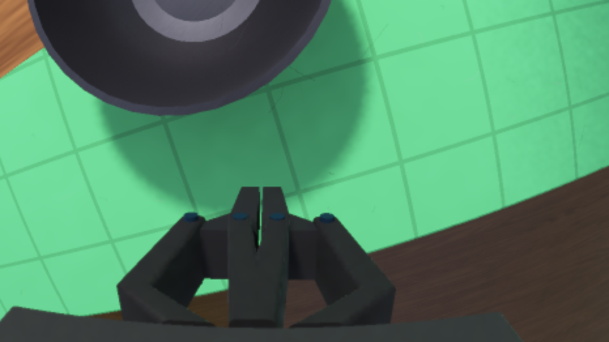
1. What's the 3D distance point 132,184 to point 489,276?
~1200 millimetres
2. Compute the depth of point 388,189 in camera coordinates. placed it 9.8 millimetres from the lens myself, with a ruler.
9.8 millimetres can't be right. It looks like about 202 millimetres.
